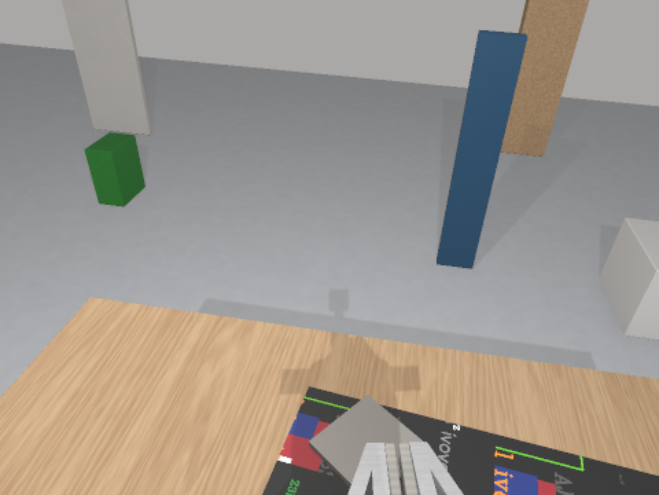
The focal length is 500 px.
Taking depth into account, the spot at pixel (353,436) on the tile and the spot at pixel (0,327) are 1.81 meters apart.
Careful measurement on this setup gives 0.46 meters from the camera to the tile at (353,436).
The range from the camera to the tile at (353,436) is 0.46 meters.
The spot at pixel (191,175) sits 2.84 meters from the camera.
